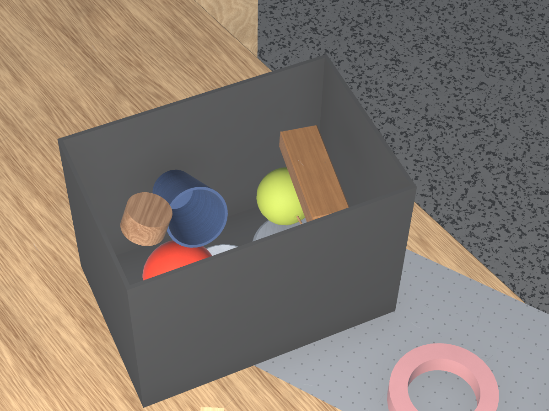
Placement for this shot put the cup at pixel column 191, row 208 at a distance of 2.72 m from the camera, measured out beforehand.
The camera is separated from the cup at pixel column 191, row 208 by 2.72 m.
